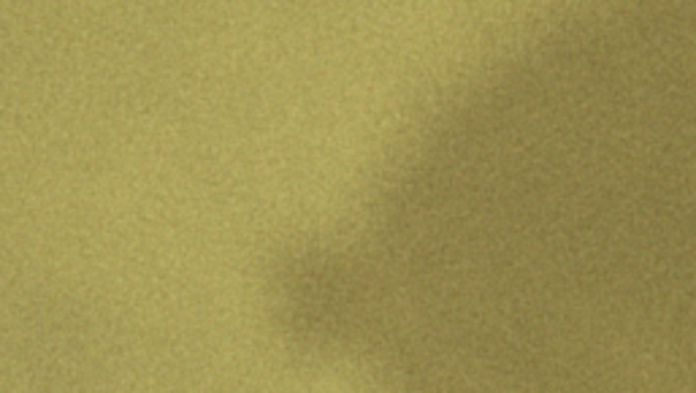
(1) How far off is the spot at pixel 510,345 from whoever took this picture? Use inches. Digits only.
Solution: 5.6
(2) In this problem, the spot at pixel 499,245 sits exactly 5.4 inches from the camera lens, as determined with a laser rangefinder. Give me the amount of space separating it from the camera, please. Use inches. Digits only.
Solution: 5.4
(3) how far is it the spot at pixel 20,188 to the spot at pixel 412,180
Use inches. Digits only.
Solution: 2.5
